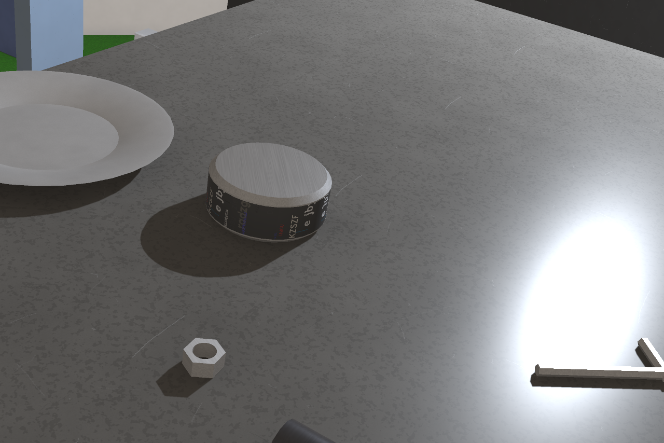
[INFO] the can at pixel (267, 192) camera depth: 0.527 metres.
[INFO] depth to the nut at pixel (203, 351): 0.435 metres.
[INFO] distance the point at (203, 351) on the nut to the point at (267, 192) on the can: 0.131 metres.
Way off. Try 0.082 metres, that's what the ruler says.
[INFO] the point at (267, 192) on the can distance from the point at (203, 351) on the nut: 0.082 metres.
